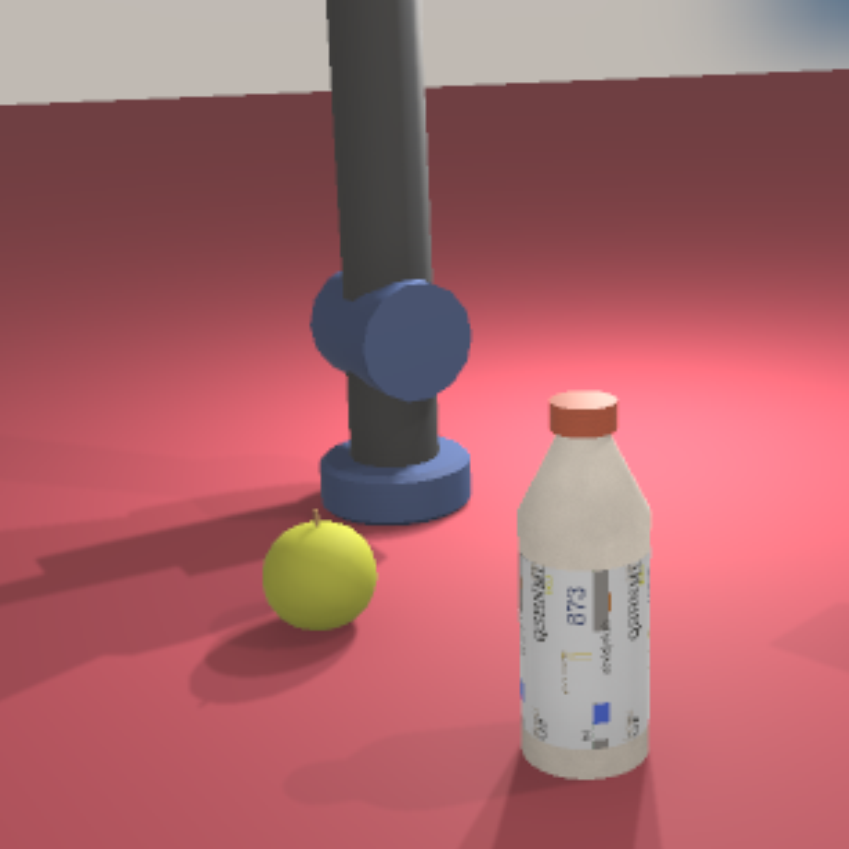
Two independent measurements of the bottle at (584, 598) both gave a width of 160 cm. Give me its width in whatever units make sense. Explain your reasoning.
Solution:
160 cm can't be right, so I'll go by the picture.
Depth: about 63.4 cm
Opposite edges: (518, 584), (648, 584)
Span in the image = 648 - 518 = 130 px
Focal length: about 1430 px
Physical span = depth * span in the image / focal length = 63.4 * 130 / 1430 = 5.8 cm
